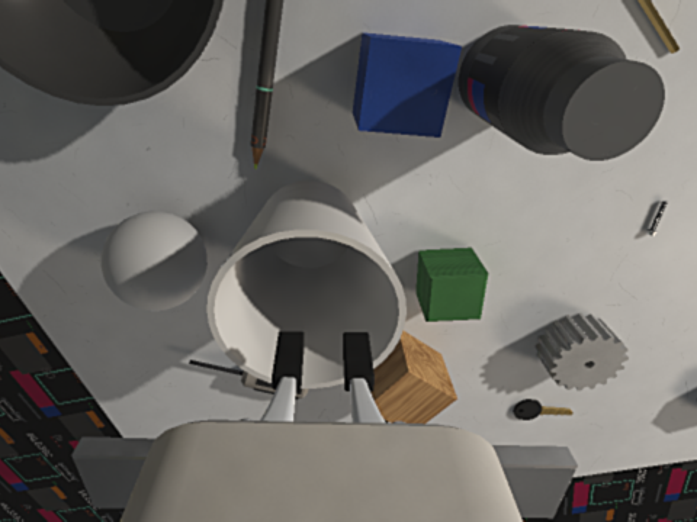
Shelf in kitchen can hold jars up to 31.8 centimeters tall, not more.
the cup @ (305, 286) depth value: 24.9 centimeters.
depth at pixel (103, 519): 167.6 centimeters.
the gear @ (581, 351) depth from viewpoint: 28.4 centimeters.
